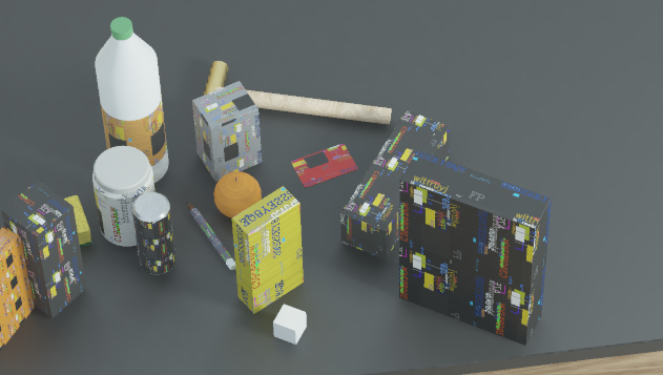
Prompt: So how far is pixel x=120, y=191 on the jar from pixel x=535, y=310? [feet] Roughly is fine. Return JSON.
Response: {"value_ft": 2}

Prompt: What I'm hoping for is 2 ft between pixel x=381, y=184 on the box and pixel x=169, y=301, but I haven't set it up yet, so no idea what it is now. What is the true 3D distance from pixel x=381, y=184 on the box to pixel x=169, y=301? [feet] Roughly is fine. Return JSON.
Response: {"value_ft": 1}

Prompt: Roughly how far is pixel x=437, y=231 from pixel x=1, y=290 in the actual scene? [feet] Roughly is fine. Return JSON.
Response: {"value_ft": 2}

